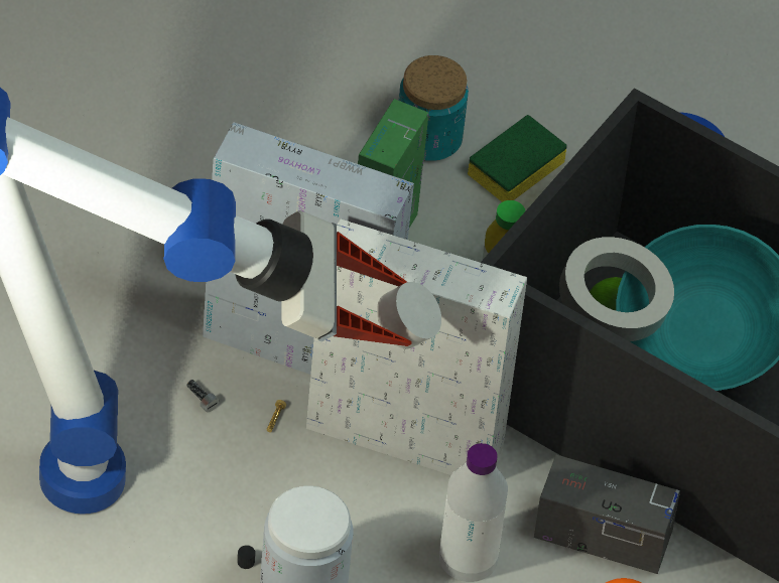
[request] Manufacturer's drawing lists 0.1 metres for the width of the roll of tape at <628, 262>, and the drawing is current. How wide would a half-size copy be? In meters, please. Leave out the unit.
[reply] 0.05
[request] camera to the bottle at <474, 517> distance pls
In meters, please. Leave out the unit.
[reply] 4.23
